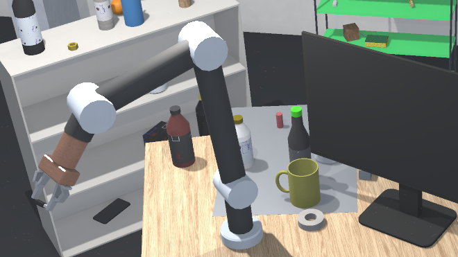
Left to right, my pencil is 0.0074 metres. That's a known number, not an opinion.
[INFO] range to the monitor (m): 2.38
